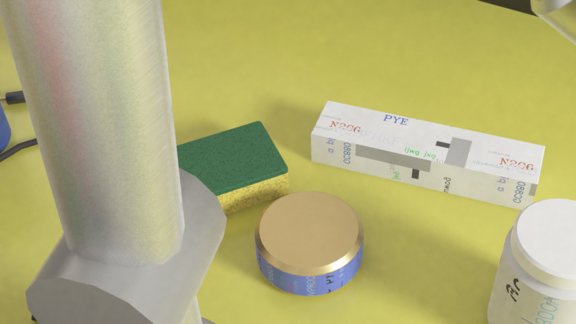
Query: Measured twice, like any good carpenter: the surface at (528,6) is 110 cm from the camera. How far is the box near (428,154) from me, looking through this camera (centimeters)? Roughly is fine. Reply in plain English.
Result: 85 cm.
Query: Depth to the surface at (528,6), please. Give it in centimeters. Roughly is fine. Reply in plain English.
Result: 110 cm from the camera.
